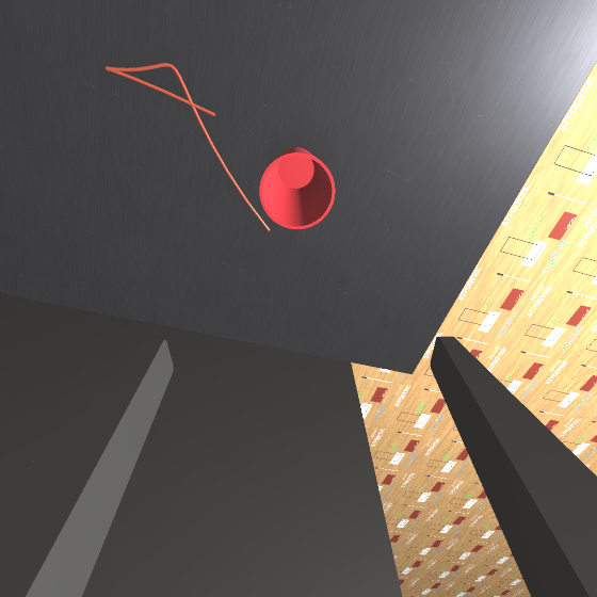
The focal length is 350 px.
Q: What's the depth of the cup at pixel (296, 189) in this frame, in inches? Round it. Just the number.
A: 17
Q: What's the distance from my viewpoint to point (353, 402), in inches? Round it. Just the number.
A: 33
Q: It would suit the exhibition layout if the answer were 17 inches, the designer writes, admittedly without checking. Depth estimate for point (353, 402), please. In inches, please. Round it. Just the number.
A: 33
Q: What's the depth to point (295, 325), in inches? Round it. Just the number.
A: 22
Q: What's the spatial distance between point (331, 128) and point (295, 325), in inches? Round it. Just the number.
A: 11
